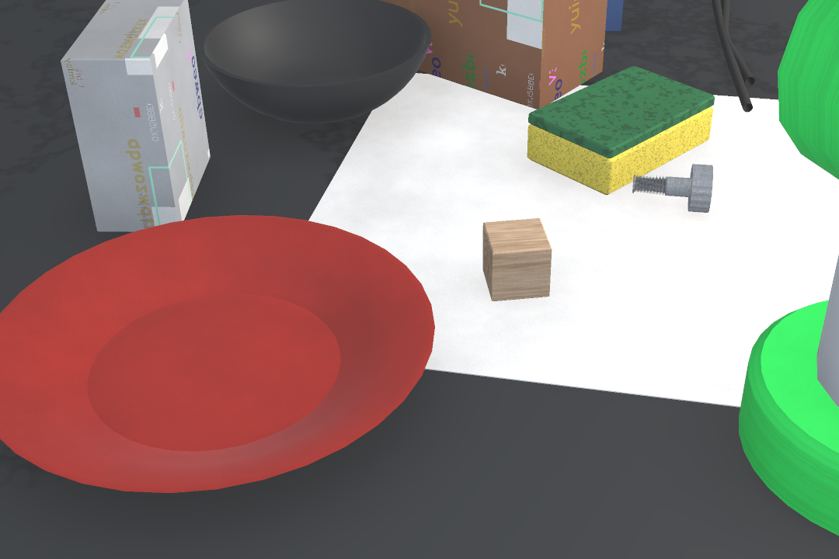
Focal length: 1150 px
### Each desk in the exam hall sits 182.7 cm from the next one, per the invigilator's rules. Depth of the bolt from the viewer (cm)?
57.4 cm

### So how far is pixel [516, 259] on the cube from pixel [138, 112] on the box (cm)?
19.1 cm

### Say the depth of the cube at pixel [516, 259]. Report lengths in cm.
50.8 cm

